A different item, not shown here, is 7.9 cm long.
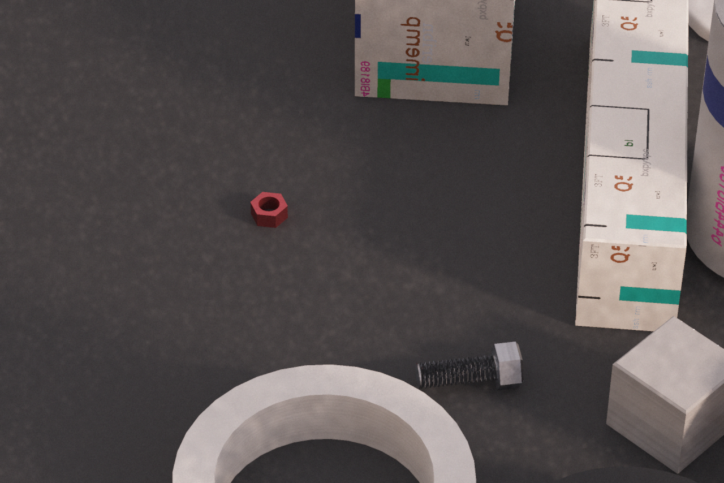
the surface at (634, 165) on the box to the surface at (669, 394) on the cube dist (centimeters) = 10.5
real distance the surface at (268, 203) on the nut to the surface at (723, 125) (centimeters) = 18.7
